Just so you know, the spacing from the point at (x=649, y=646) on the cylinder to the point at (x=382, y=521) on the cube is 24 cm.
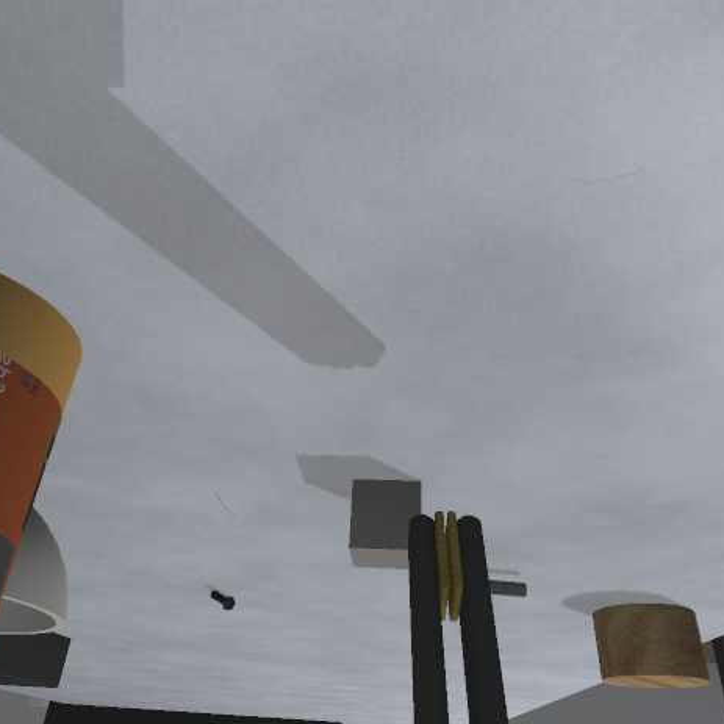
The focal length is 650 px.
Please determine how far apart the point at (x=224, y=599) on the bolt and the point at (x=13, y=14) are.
40.2 cm

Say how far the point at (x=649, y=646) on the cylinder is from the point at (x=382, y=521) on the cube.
24 cm

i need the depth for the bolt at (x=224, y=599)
43.7 cm

